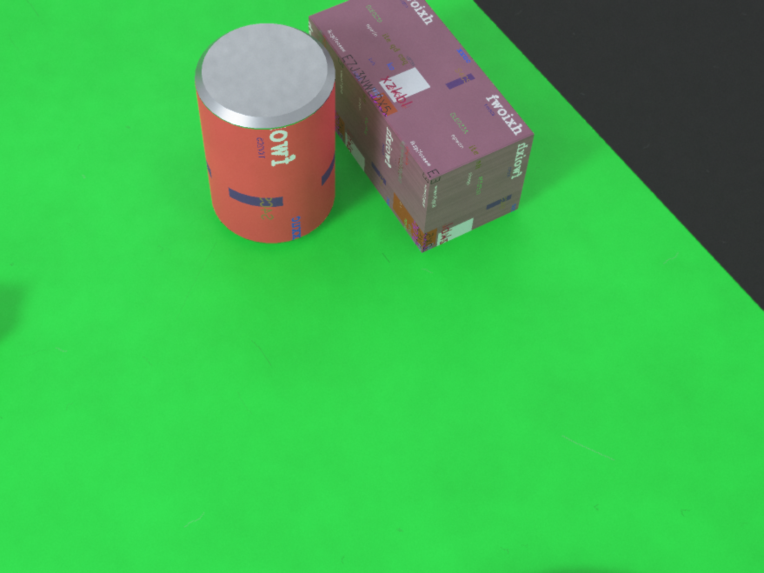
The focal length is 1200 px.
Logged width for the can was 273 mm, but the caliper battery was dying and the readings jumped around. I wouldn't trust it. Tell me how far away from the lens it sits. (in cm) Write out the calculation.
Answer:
Real size ≈ 7.1 cm
Opposite edges: (202, 133), (335, 133)
Apparent size = 335 - 202 = 133 px
Depth = focal length × real size / apparent size = 1200 × 7.1 / 133 = 64.1 cm
